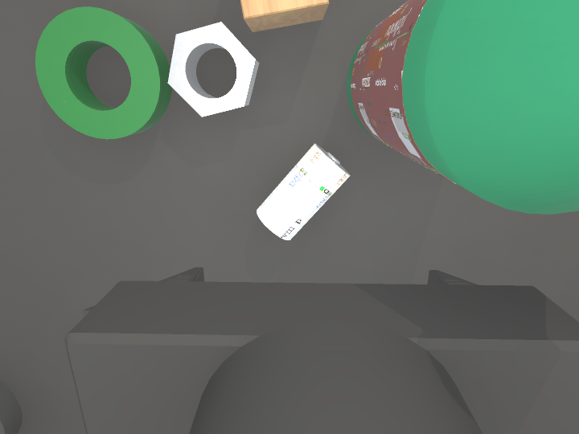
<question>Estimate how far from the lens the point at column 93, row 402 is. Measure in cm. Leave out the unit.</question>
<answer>9.5</answer>
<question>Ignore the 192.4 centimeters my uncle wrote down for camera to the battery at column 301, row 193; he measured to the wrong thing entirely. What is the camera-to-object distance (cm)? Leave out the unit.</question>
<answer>18.6</answer>
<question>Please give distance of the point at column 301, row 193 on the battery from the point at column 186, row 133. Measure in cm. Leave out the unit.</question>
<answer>7.5</answer>
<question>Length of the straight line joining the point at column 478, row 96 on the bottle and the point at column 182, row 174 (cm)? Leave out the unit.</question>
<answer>17.2</answer>
